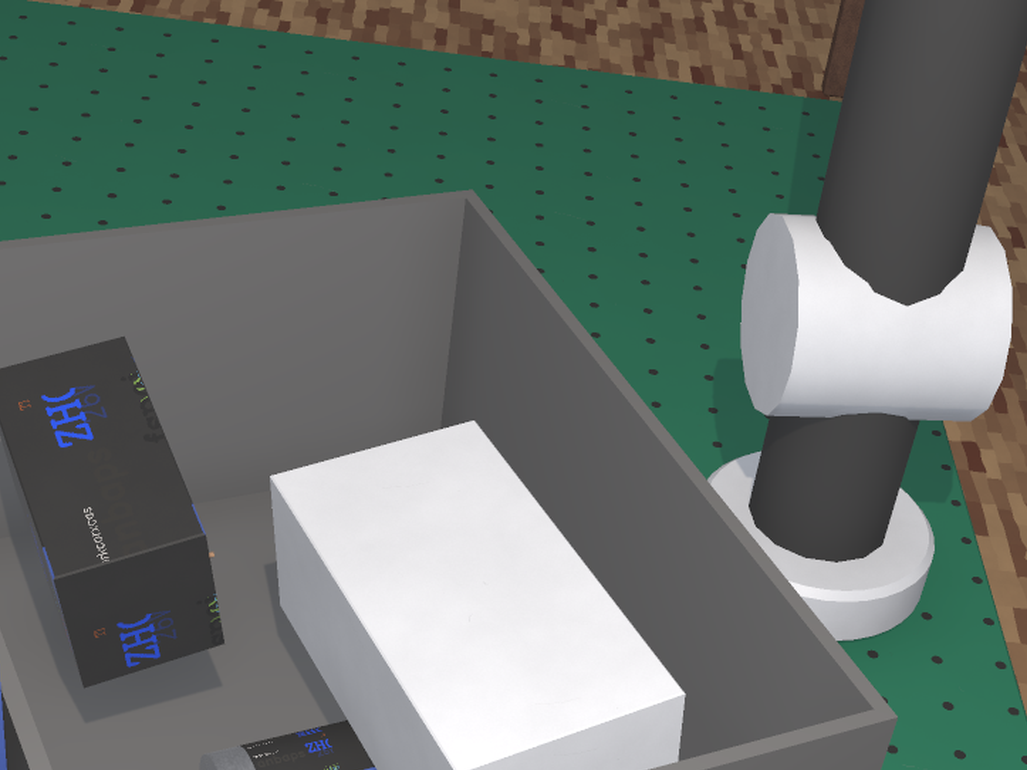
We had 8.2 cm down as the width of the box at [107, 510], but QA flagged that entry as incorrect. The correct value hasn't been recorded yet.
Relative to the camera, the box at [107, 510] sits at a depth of 78.6 cm.
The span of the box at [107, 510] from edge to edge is 6.3 cm.
